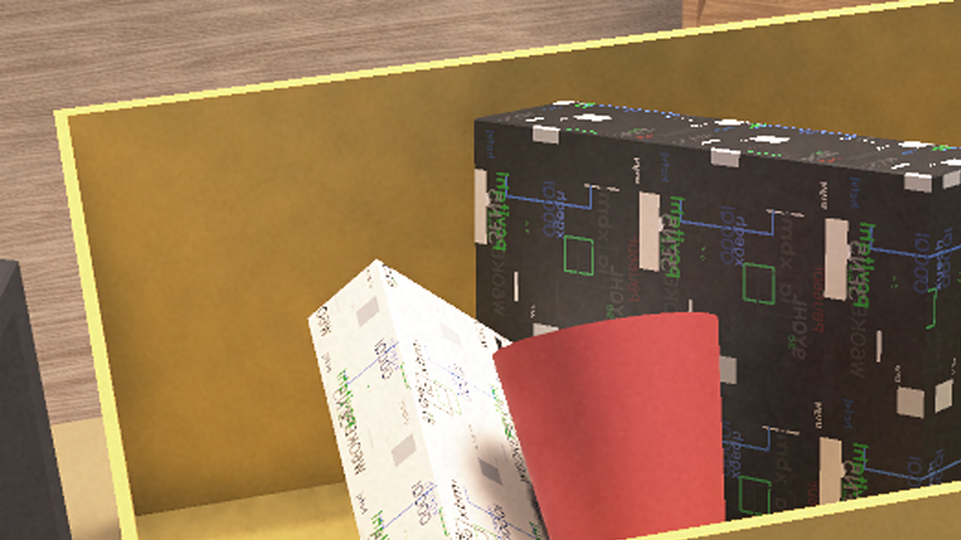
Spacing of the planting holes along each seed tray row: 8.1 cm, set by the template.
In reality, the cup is 7.1 cm wide.
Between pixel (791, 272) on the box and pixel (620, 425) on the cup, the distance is 10.8 cm.
